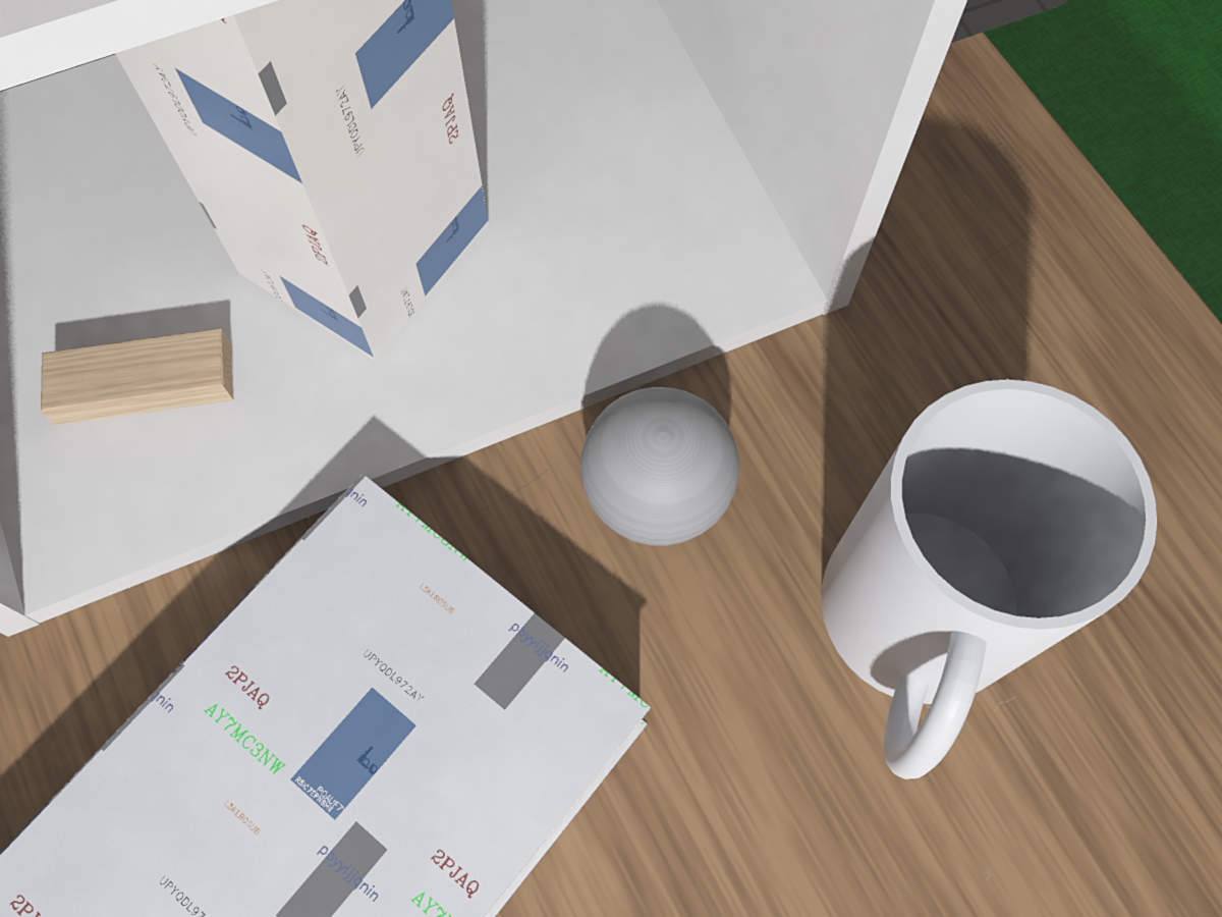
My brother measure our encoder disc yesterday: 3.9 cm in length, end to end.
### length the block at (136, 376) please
6.9 cm.

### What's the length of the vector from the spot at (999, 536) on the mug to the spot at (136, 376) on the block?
32.2 cm.

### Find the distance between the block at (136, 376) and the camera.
43.9 cm.

